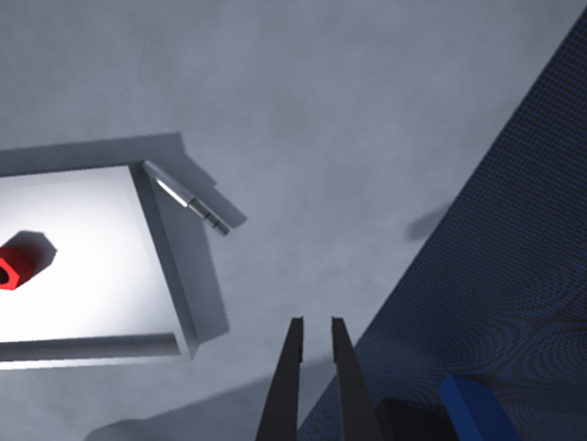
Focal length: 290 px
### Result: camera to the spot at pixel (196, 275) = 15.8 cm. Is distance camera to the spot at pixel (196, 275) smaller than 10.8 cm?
No.

